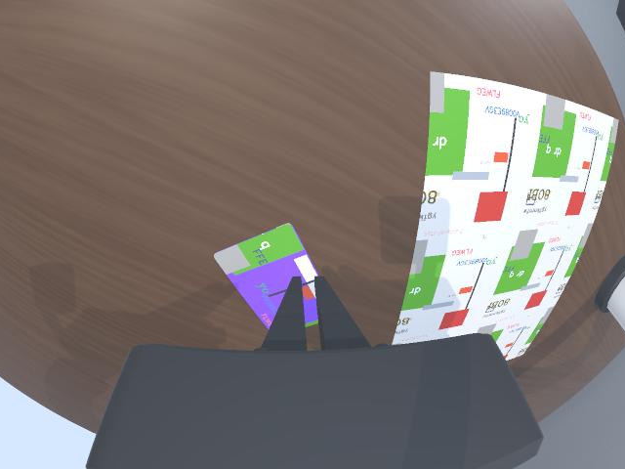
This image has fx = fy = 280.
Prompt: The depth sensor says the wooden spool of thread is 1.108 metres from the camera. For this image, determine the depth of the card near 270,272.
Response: Roughly 0.176 metres.

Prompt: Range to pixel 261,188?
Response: That's 0.148 metres.

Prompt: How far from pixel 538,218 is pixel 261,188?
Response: It's about 0.205 metres.

